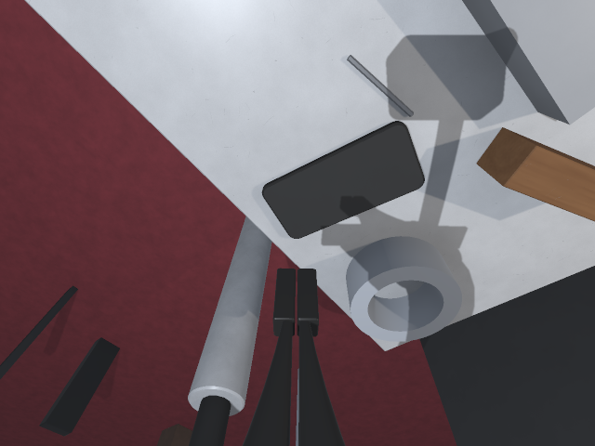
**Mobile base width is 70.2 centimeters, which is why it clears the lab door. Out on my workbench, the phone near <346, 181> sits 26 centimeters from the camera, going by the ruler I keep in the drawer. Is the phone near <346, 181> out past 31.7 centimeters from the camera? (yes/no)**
No.

